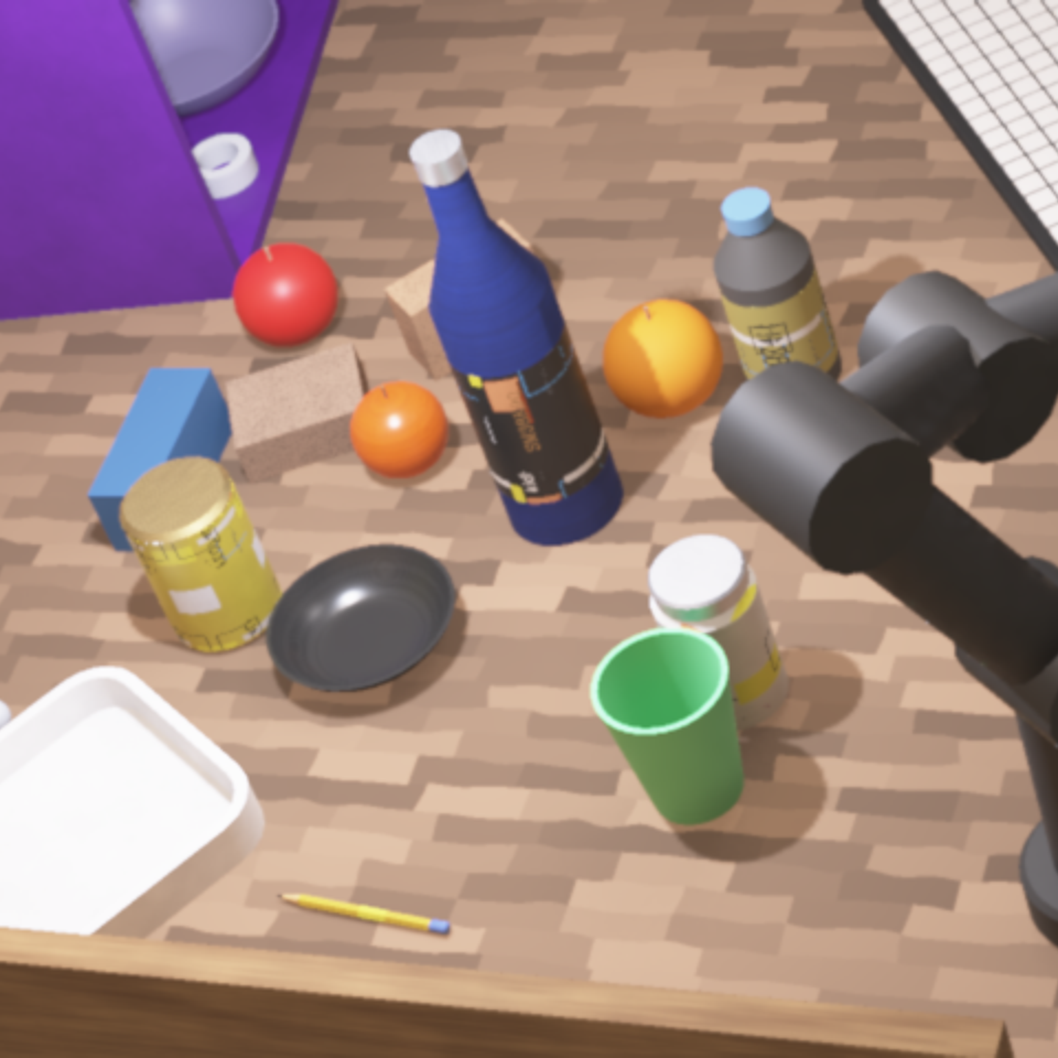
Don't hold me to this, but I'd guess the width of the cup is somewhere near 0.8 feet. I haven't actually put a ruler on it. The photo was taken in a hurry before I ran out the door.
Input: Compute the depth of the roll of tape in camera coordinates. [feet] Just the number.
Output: 8.4
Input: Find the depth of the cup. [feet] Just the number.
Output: 6.7
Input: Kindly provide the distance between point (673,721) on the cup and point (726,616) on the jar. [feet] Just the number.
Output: 0.3
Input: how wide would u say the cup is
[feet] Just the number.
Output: 0.2
